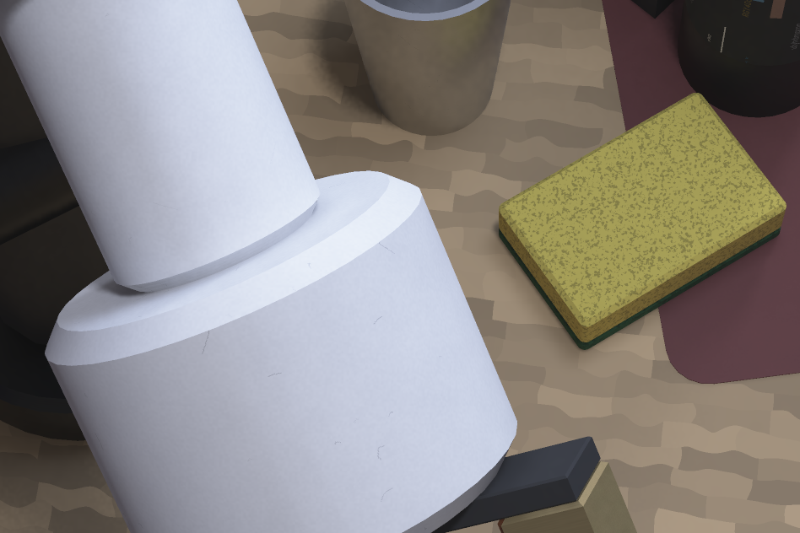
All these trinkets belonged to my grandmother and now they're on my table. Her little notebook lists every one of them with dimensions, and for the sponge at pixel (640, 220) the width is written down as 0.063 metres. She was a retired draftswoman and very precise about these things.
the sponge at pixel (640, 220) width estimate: 0.063 metres
